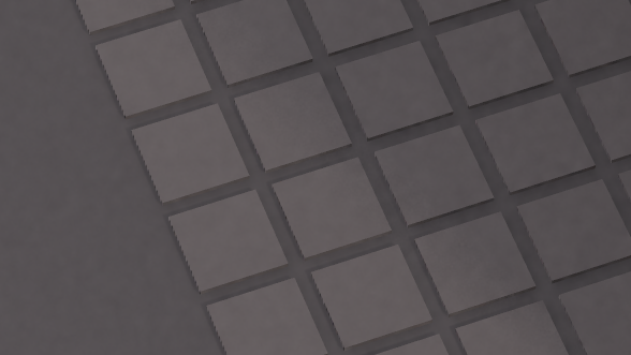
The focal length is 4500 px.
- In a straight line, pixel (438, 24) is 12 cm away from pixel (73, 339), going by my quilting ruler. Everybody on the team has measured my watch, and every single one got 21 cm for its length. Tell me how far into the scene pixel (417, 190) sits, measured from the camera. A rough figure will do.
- approx. 103 cm
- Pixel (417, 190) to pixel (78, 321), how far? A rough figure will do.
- approx. 8 cm
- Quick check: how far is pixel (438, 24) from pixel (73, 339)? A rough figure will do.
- 12 cm
